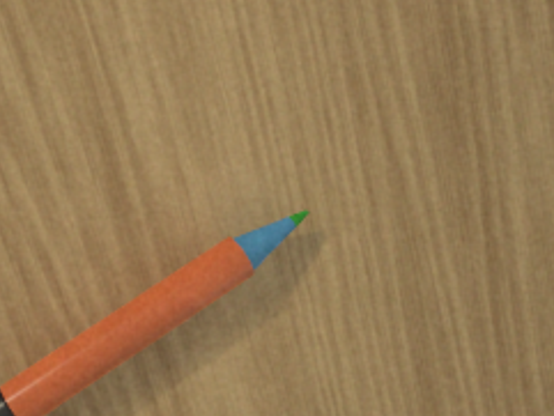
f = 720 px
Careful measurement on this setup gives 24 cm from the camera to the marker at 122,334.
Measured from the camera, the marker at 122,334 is 24 cm away.
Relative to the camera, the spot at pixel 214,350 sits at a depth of 27.4 cm.
